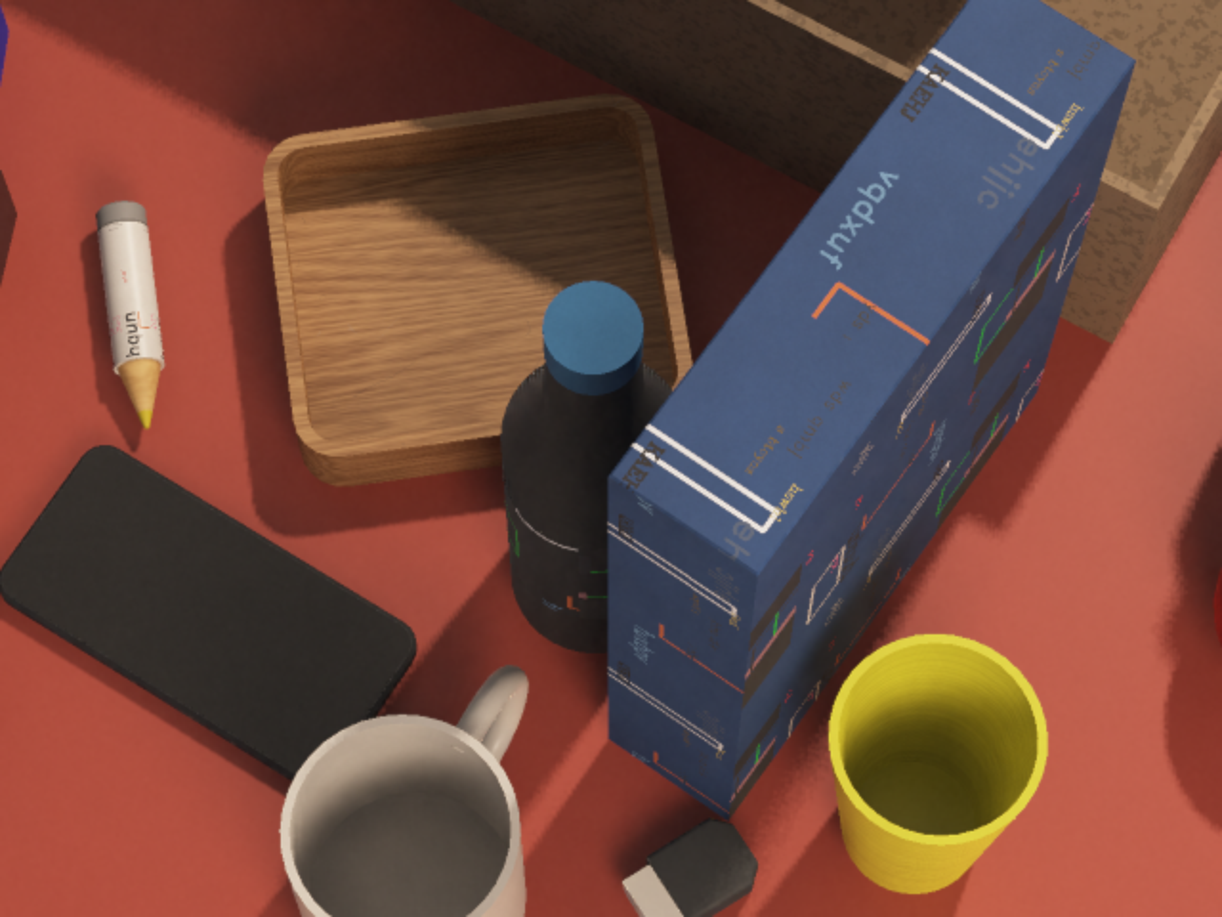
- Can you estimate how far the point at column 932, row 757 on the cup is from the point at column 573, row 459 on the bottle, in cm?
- approximately 20.5 cm
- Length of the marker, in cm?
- approximately 8.6 cm
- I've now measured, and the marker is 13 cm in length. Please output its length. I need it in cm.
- 13 cm
